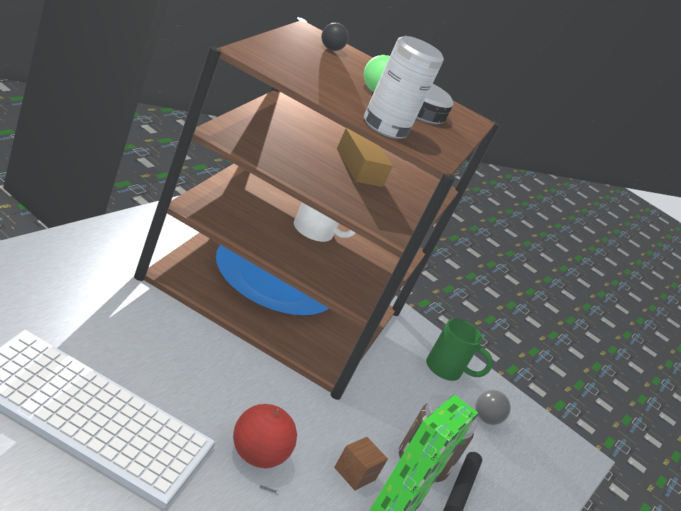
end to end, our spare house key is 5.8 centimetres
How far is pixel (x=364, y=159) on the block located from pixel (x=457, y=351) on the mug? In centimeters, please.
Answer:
Straight-line distance, pixel (x=364, y=159) on the block to pixel (x=457, y=351) on the mug: 36.9 cm.
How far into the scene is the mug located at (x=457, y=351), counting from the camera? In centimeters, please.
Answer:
The distance from the camera to the mug located at (x=457, y=351) is 145.3 cm.
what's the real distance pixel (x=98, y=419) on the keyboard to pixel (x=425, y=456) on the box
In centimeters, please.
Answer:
In the real scene, pixel (x=98, y=419) on the keyboard and pixel (x=425, y=456) on the box are separated by 40.9 cm, point to point.
